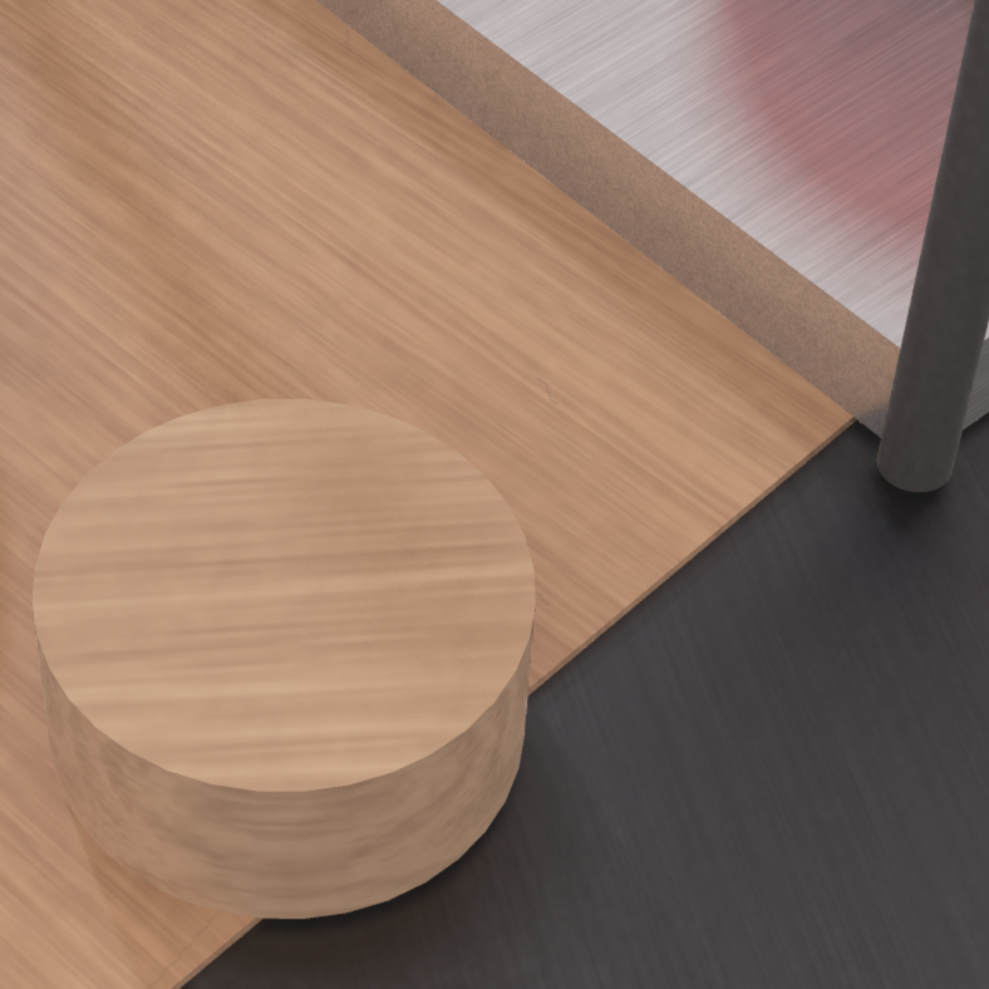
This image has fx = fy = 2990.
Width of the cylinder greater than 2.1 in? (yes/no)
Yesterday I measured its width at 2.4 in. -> Yes
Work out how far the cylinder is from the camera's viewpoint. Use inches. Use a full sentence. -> The depth at the cylinder is 14.6 in.
